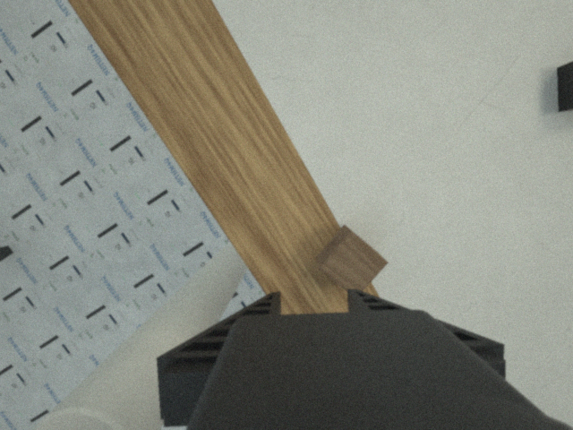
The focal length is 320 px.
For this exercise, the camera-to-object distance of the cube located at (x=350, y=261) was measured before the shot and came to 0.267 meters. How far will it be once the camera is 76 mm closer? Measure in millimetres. 191 mm
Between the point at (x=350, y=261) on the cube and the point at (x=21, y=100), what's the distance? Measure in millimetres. Approx. 1672 mm
